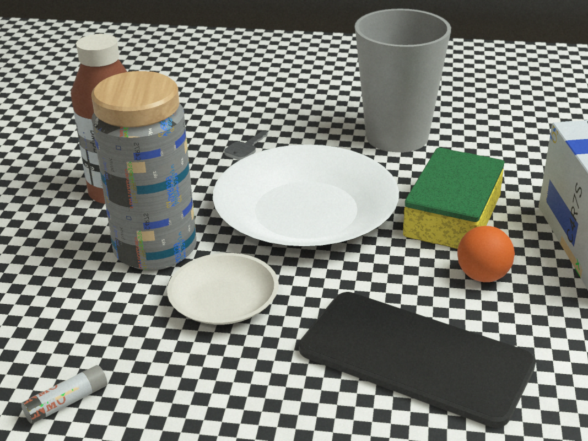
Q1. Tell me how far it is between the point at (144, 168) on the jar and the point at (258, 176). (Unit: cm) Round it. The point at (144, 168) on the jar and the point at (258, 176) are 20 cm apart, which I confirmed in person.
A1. 20 cm

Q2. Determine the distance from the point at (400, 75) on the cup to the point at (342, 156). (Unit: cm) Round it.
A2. 11 cm

